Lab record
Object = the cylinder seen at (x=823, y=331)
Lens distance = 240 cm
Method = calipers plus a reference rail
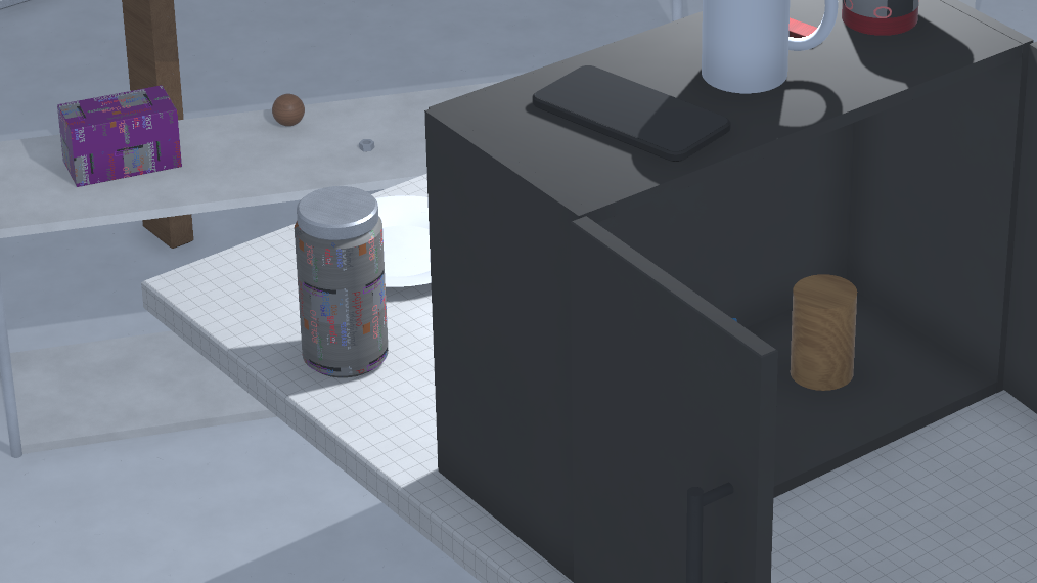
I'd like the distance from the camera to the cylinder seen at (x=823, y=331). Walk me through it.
Distance from the camera ≈ 240.0 cm (your figure)
No estimate is needed, so the answer is 240.0 cm.
